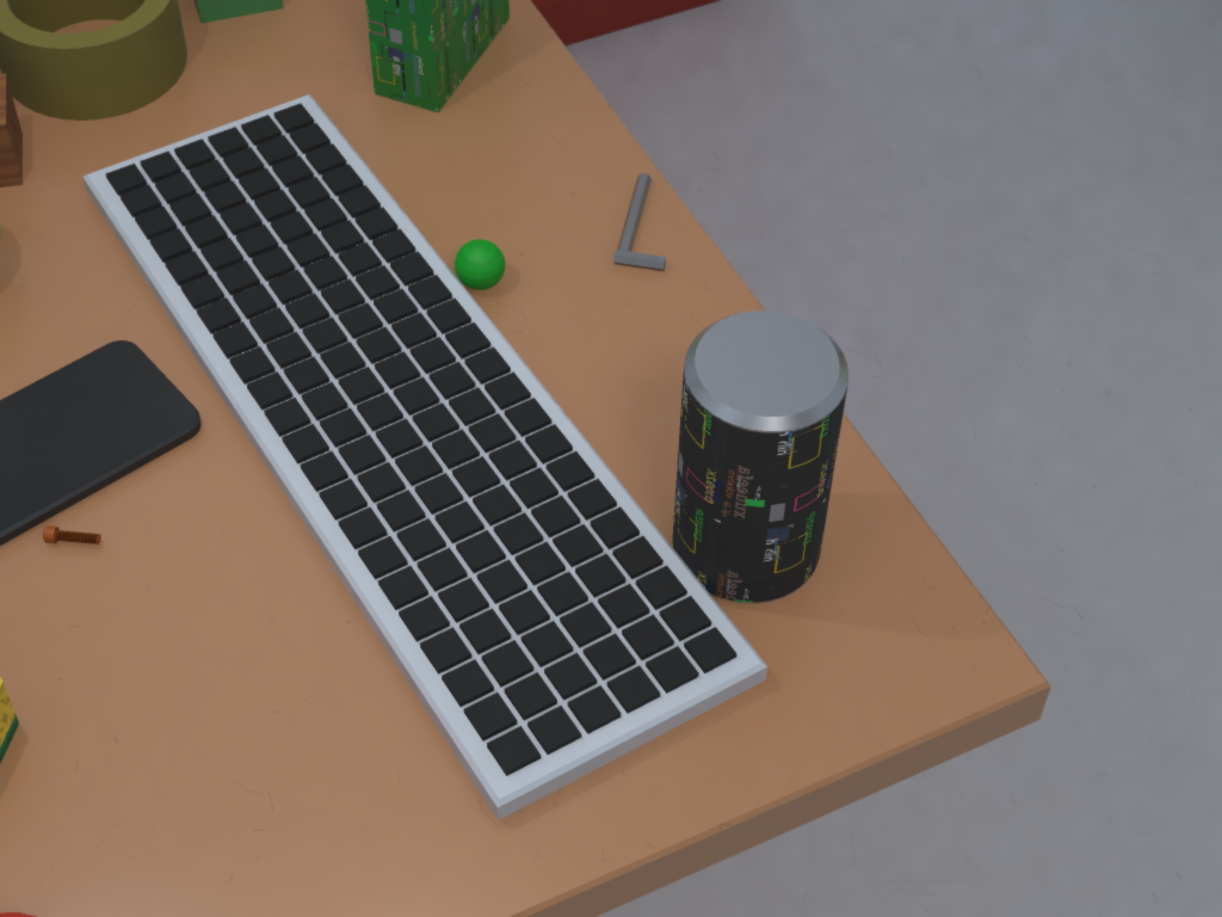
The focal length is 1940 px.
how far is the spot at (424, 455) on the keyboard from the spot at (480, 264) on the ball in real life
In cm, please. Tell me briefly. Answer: About 12 cm, straight-line.
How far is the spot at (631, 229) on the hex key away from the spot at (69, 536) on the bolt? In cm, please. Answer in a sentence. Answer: I get 32 cm.
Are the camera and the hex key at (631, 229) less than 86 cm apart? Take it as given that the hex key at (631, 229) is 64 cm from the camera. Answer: Yes.
